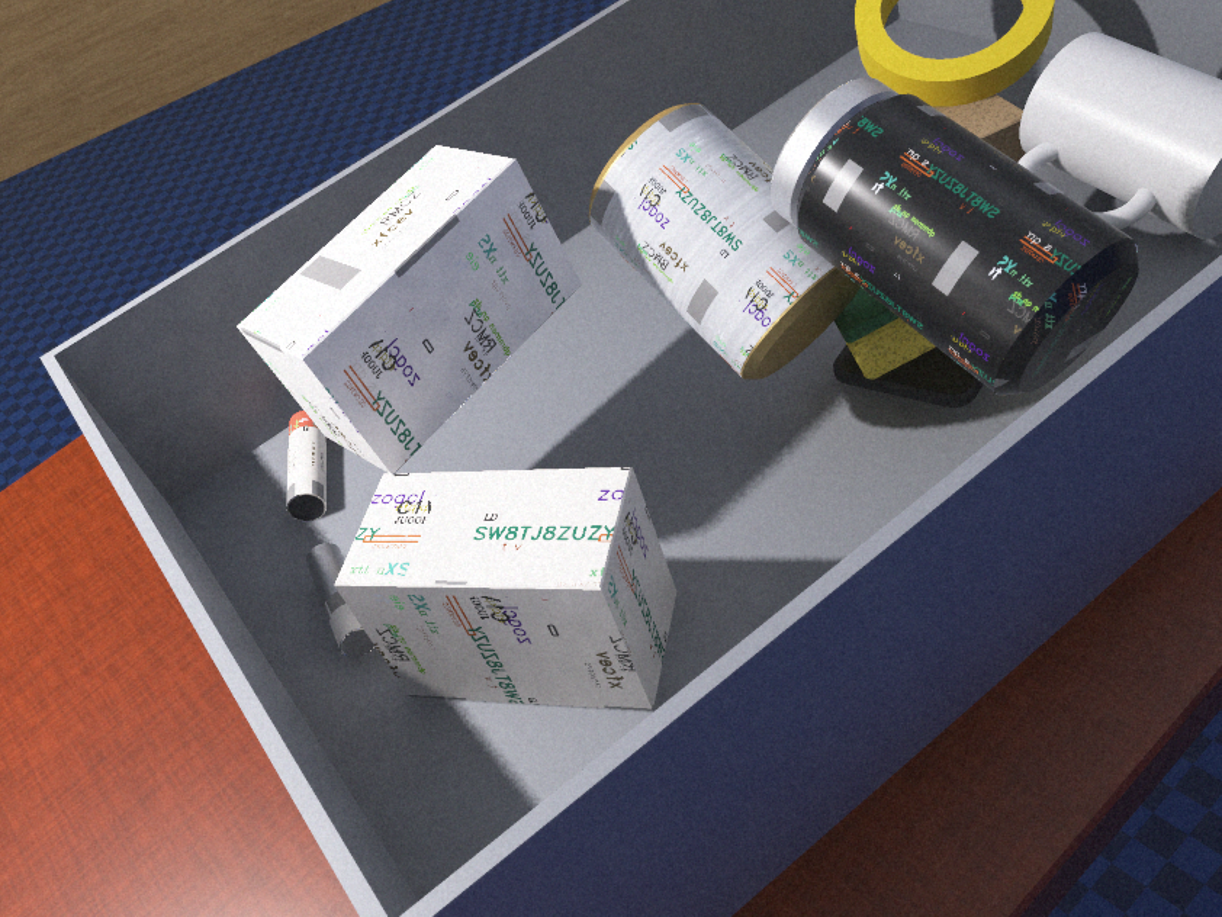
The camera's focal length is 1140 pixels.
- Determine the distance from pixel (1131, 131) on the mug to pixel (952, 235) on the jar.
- 8.3 inches
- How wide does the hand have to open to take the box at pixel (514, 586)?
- 4 inches
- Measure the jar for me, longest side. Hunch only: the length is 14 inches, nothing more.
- 5.3 inches
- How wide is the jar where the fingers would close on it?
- 2.6 inches
